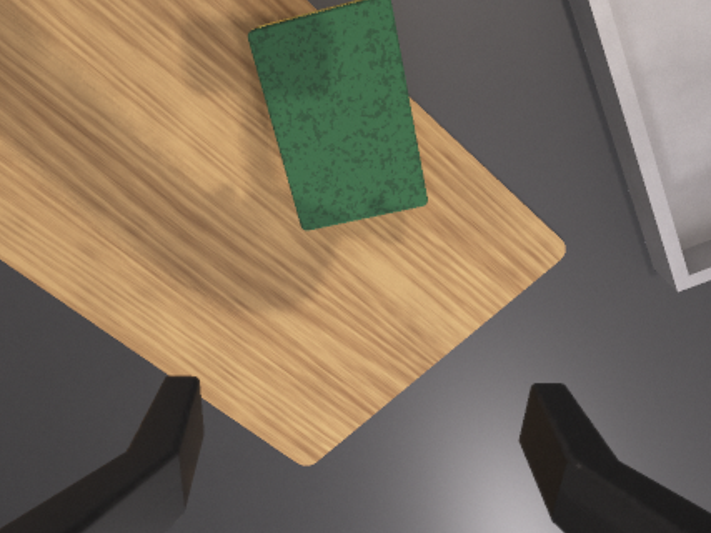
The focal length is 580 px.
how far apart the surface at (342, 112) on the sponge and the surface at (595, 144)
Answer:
14 cm.
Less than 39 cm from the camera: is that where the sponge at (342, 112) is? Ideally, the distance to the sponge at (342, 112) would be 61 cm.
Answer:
Yes.
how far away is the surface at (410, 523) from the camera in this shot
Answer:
44 cm.
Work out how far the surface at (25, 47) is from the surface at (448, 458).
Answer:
36 cm.
